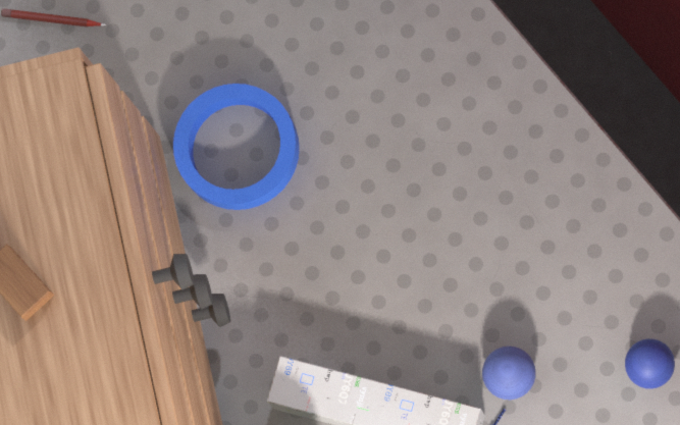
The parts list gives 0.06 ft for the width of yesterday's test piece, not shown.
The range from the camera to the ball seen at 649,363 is 8.3 ft.
